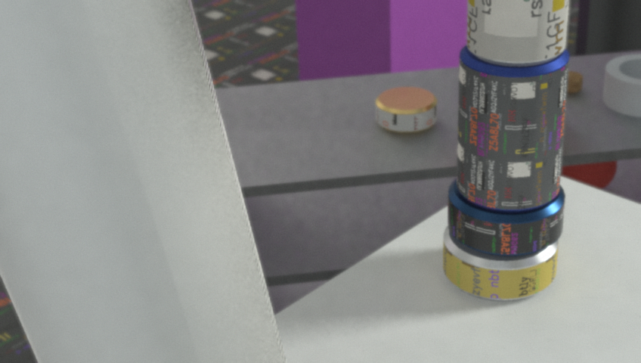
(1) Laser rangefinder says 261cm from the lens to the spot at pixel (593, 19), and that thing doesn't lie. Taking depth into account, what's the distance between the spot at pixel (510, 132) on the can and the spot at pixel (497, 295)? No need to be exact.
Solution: It comes to 11cm.
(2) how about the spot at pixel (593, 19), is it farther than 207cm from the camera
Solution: yep
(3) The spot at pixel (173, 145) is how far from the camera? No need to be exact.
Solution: It's 24cm away.
